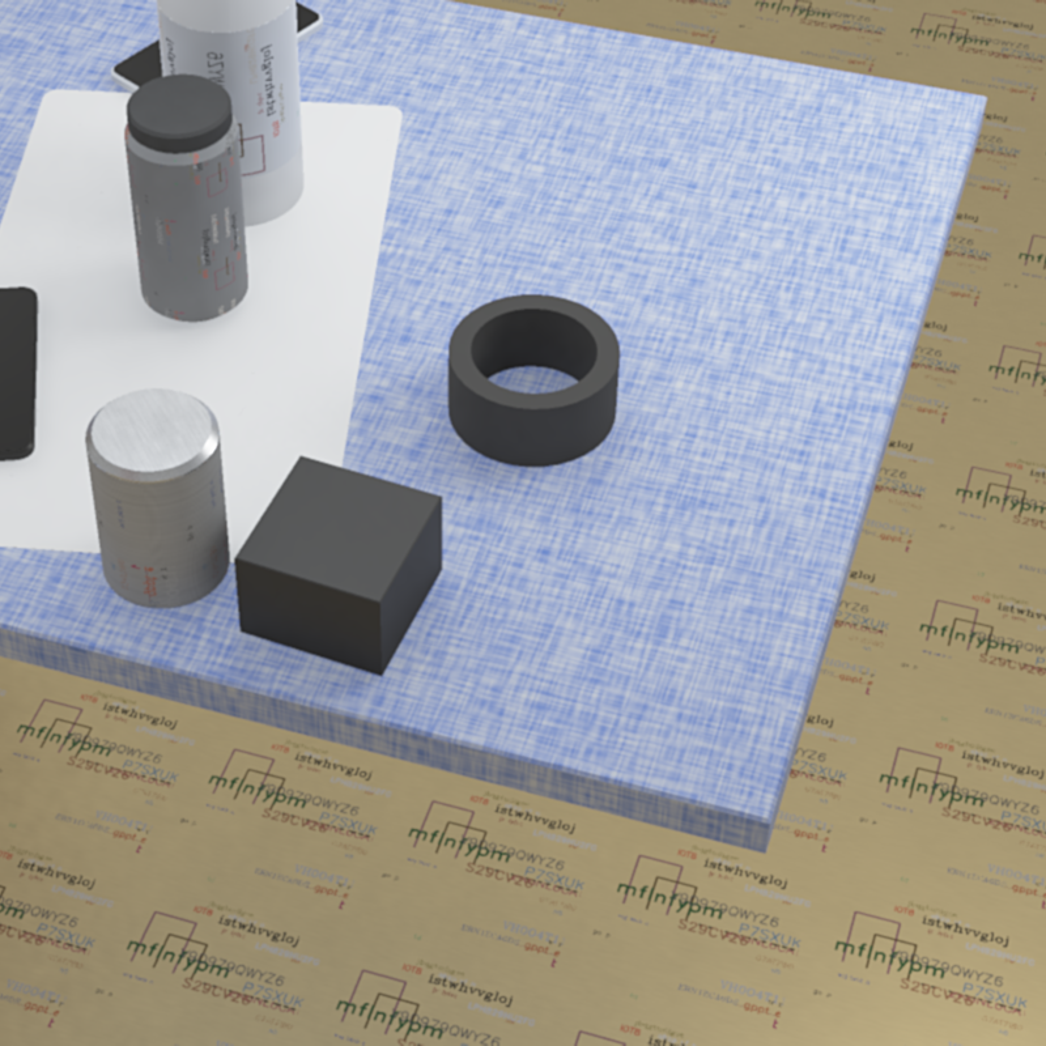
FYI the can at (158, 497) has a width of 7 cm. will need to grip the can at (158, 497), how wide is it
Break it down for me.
Physical span = 7.0 cm (as stated)
Answer: 7.0 cm
